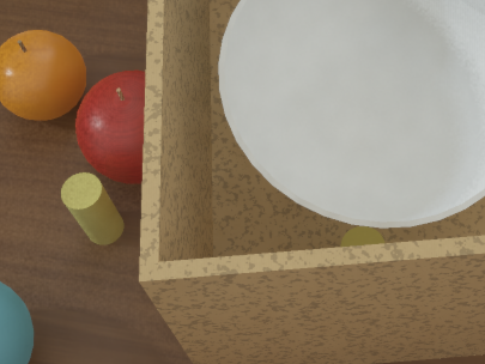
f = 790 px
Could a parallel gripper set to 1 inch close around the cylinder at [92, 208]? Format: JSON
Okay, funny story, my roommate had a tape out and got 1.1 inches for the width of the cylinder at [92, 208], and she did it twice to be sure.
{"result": false}
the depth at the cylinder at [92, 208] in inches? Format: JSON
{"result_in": 22.8}
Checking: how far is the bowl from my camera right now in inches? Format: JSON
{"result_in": 21.6}
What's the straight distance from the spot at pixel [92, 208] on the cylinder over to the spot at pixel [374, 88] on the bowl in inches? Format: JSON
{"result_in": 8.8}
